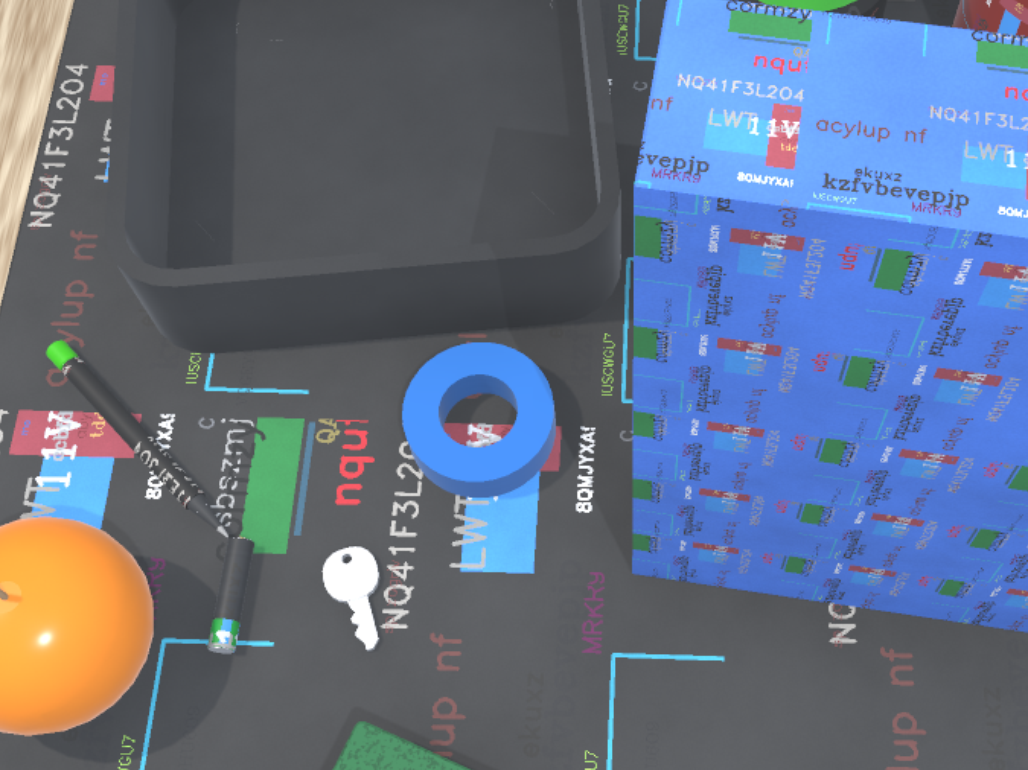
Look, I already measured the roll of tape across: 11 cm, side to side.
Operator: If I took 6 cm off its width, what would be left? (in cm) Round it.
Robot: 5 cm.
